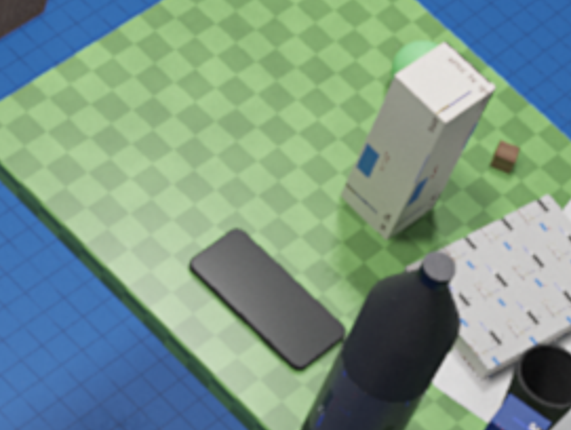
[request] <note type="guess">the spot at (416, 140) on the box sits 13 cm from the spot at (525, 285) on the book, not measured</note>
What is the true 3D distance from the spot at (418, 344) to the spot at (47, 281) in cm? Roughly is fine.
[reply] Around 137 cm.
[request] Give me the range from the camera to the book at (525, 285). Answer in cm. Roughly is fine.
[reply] Around 248 cm.
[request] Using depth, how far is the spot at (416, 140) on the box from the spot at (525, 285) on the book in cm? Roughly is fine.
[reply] Around 21 cm.
